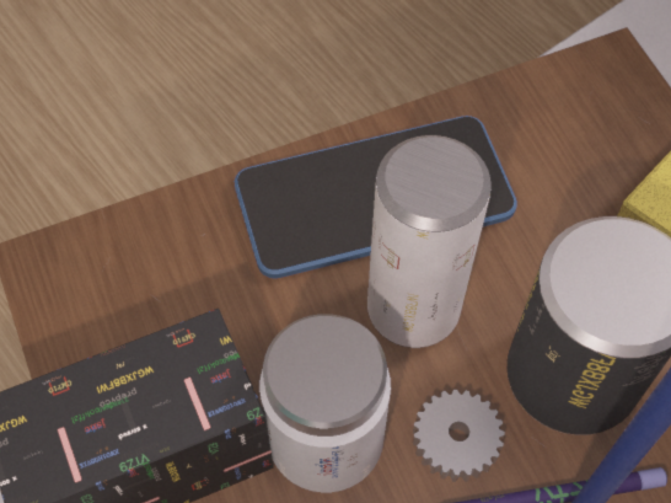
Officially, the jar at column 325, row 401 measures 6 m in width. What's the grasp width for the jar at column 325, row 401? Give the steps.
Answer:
6 m can't be right, so I'll go by the picture.
Depth ≈ 48.2 cm
Edges: (262, 402), (387, 402)
Span in pixels = 387 - 262 = 125 px
Focal length ≈ 1030 px
Real span = depth × span in pixels / focal length = 48.2 × 125 / 1030 = 5.8 cm
